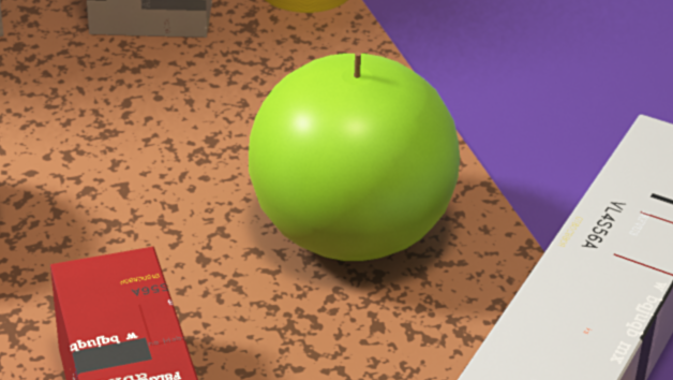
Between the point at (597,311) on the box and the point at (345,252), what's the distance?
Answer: approximately 10 centimetres
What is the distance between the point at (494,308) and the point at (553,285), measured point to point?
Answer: approximately 4.7 centimetres
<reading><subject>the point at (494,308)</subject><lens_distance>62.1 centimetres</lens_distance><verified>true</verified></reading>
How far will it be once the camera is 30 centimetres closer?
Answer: 32.1 centimetres
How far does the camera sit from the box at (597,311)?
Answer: approximately 56.8 centimetres
